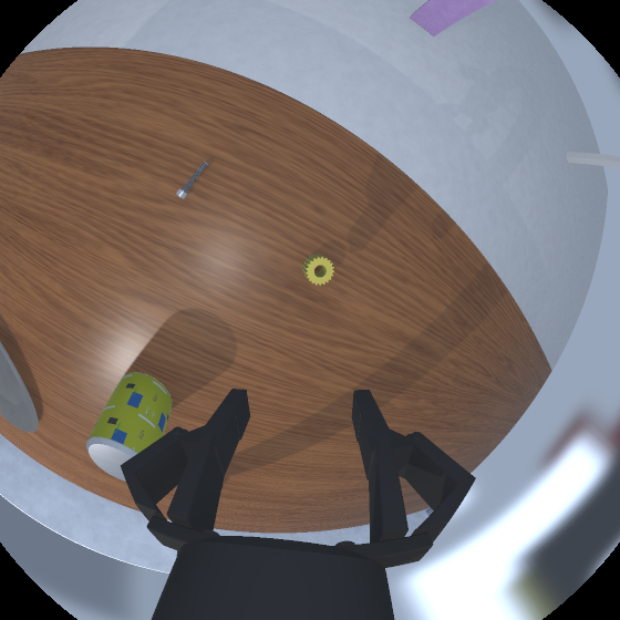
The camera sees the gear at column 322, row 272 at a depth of 226mm.
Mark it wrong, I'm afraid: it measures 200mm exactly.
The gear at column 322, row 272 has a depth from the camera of 200mm.
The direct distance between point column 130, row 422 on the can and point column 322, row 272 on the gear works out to 207mm.
